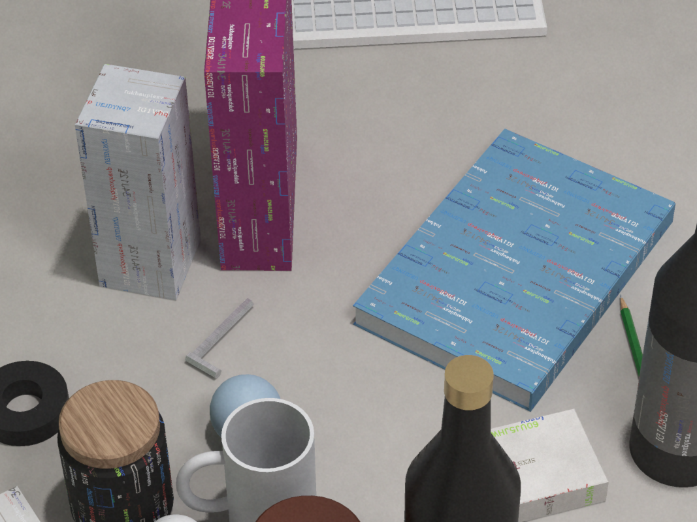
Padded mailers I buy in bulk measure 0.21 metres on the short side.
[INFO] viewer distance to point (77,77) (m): 1.86
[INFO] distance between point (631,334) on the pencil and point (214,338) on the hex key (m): 0.34
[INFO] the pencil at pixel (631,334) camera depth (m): 1.63
